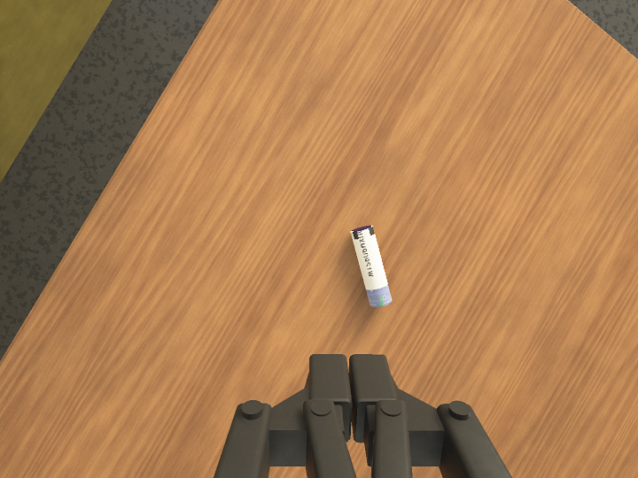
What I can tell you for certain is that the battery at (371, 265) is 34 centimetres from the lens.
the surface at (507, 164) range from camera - 37.3 centimetres
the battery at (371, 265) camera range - 34 centimetres
